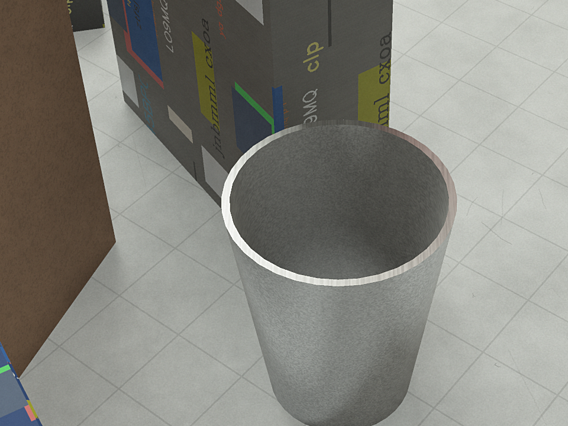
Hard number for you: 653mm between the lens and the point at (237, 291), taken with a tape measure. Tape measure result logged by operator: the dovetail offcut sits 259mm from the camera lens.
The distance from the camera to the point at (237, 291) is 653mm.
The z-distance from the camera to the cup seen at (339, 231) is 594mm.
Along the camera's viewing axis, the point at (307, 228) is 589mm out.
